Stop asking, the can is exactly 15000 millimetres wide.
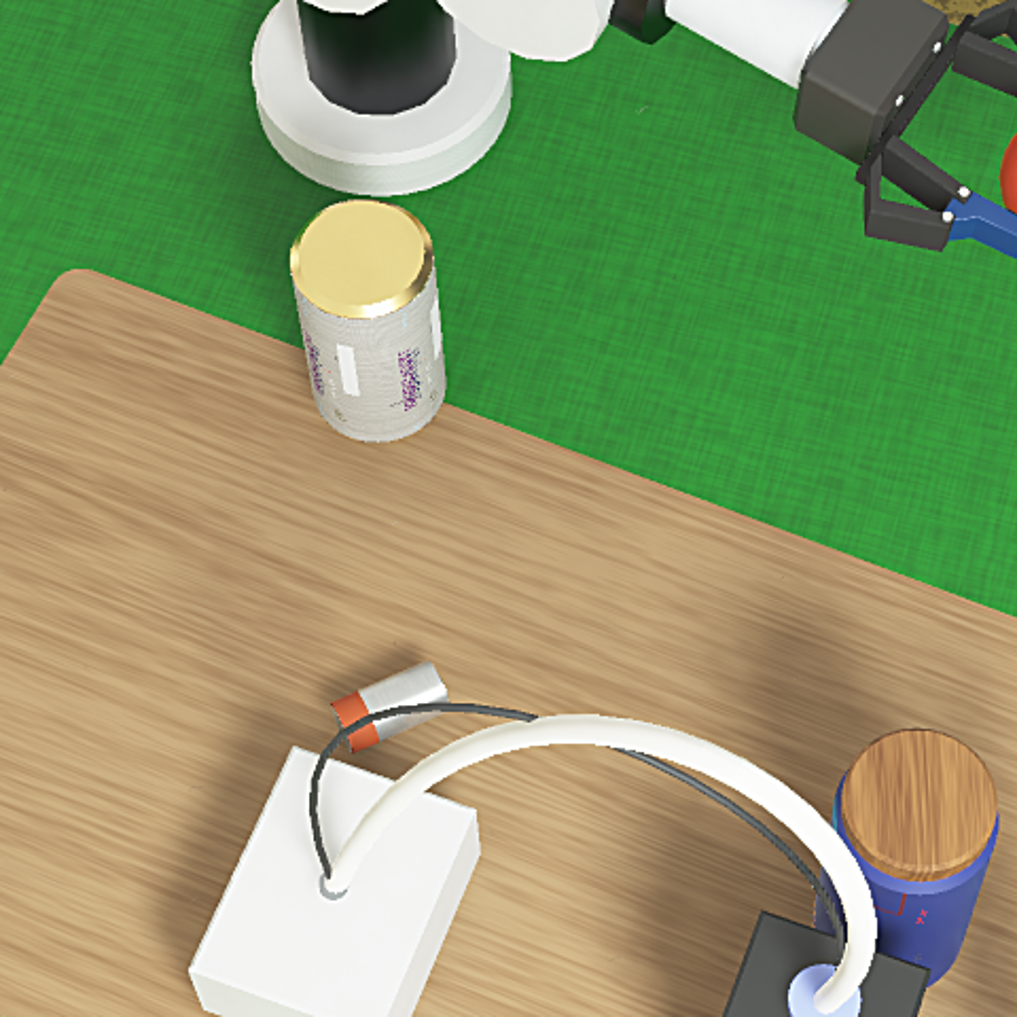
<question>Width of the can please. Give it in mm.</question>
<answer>About 64 millimetres, going by the photo. Is 15000 millimetres a typo?</answer>
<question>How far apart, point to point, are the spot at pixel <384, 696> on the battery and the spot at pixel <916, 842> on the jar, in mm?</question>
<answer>287 millimetres</answer>
